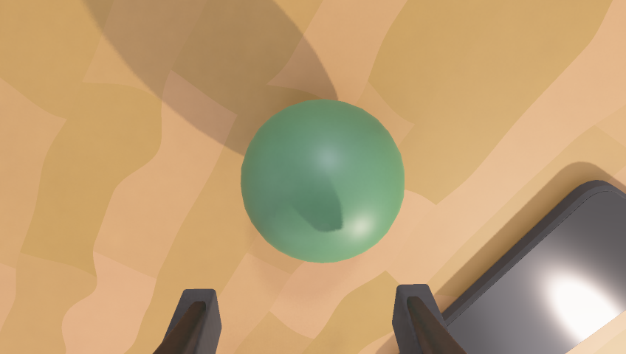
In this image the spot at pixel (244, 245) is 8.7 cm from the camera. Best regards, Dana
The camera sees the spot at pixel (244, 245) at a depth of 8.7 cm.
